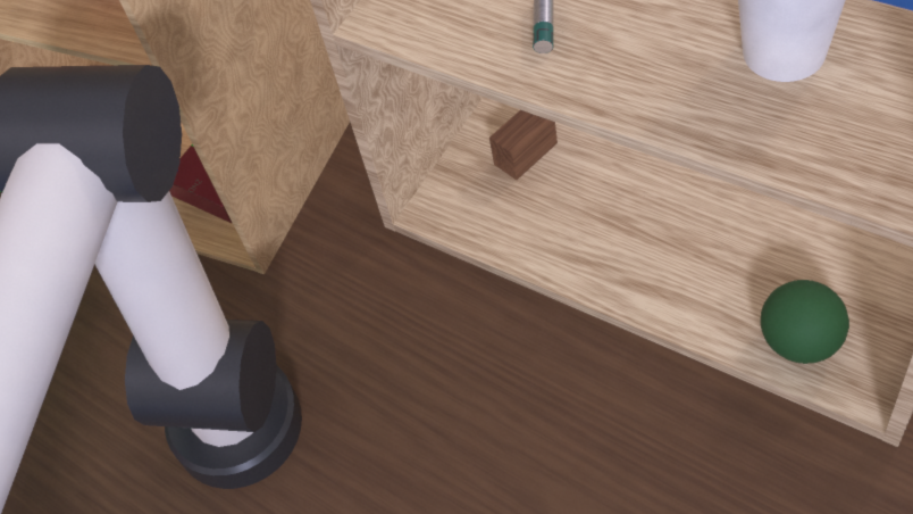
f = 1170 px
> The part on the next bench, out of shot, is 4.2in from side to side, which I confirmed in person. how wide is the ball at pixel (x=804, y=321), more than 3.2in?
no
